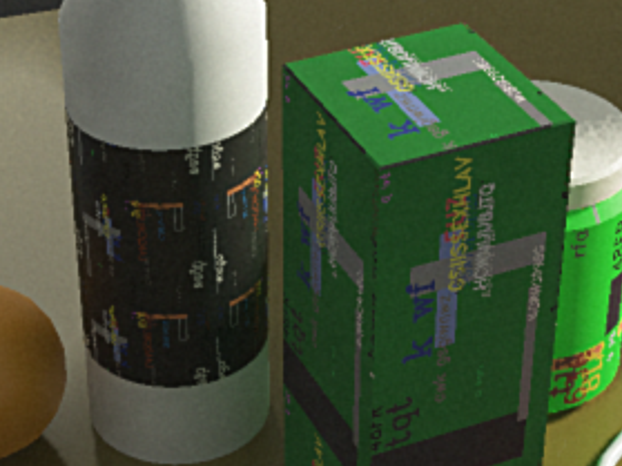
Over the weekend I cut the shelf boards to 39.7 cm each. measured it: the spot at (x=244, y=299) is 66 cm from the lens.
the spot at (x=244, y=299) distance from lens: 66 cm
